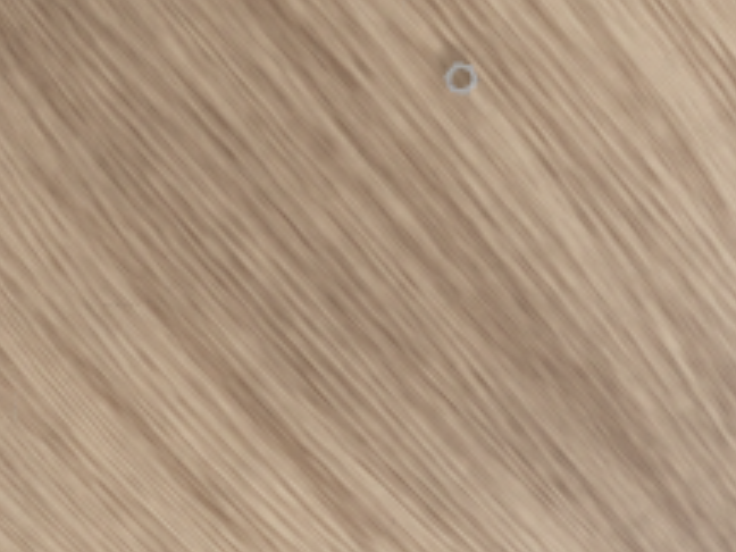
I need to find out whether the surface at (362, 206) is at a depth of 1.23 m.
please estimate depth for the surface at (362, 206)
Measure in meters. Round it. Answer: 0.24 m
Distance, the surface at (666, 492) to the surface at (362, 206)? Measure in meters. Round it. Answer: 0.16 m
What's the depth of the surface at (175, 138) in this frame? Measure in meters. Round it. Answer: 0.25 m
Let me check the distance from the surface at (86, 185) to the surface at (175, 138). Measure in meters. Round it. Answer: 0.04 m
